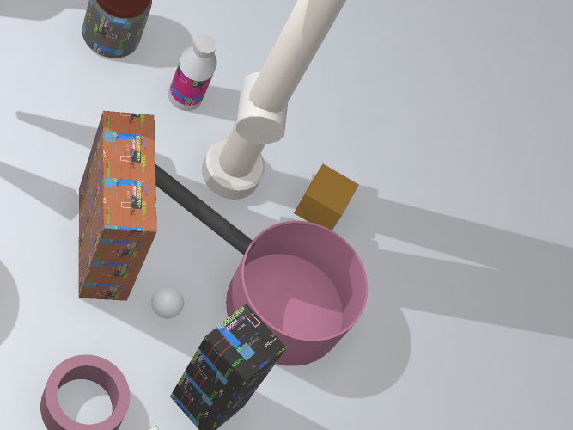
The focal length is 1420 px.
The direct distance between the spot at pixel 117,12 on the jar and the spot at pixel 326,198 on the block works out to 1.3 feet.
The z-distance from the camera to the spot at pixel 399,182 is 6.8 feet.
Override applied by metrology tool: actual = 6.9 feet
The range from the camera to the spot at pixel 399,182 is 6.9 feet.
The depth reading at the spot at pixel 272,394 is 6.2 feet.
